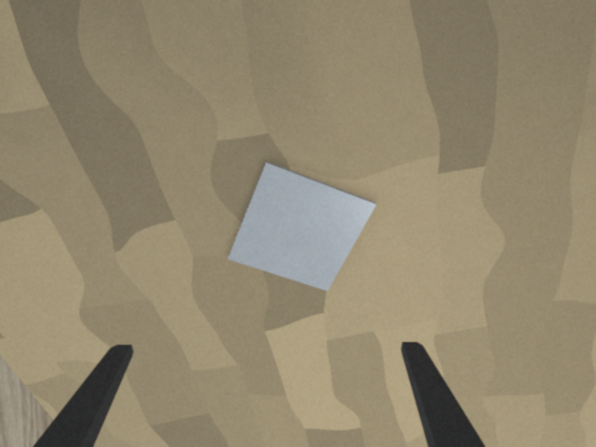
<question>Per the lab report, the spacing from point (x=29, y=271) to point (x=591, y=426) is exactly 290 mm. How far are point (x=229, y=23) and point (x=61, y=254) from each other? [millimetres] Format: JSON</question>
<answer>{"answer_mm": 109}</answer>
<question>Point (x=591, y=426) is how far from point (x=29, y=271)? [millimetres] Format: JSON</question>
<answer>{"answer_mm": 290}</answer>
